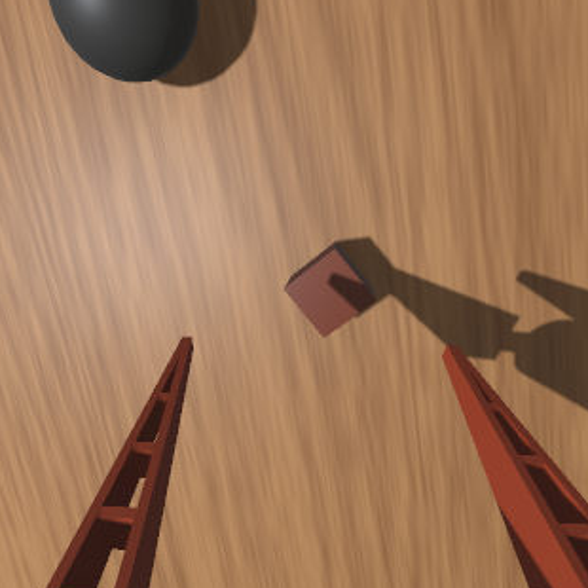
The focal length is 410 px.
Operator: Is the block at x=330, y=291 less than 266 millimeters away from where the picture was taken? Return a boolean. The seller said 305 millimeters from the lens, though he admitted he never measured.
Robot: true
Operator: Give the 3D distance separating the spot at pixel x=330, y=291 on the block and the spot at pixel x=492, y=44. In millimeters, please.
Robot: 132
